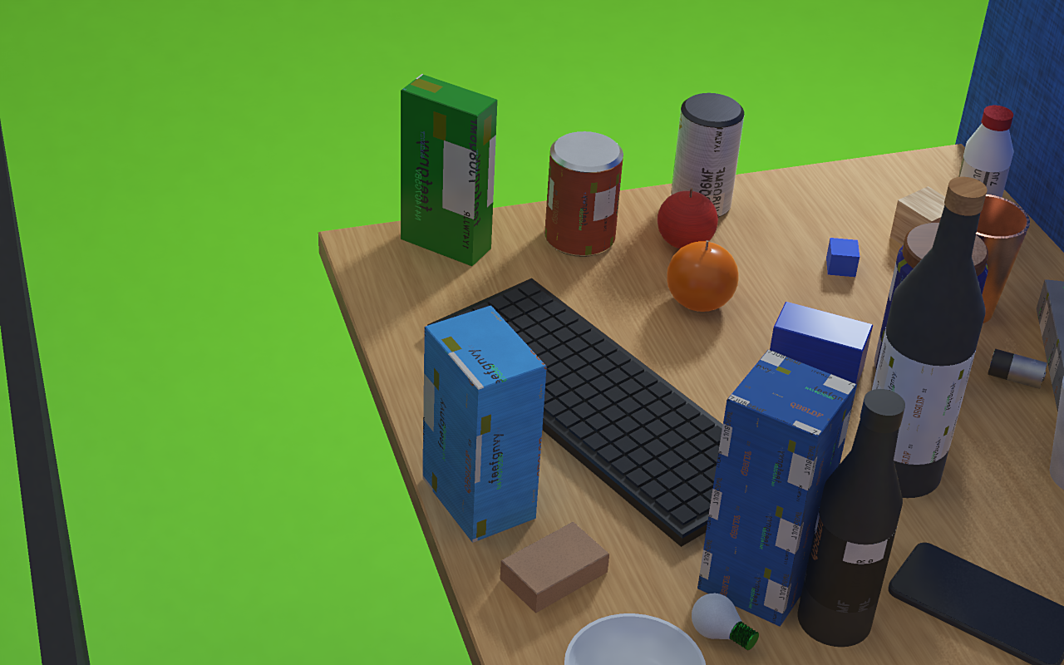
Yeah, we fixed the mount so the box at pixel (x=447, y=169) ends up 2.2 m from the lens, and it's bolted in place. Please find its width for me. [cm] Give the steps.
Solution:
Depth ≈ 220.0 cm (your figure)
Opposite edges: (401, 168), (494, 172)
Apparent size = √((494 - 401)² + (172 - 168)²) = 93 px
Focal length ≈ 1720 px
Actual size = depth × apparent size / focal length = 220.0 × 93 / 1720 = 11.9 cm
